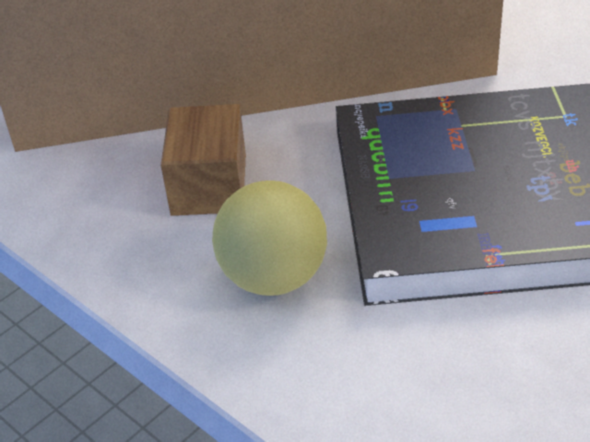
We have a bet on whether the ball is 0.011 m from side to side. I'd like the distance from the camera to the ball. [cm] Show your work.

Actual span ≈ 5.5 cm
Edges: (212, 238), (326, 238)
Apparent span = 326 - 212 = 114 px
Focal length ≈ 1030 px
Depth = focal length · actual span / apparent span = 1030 · 5.5 / 114 = 49.7 cm
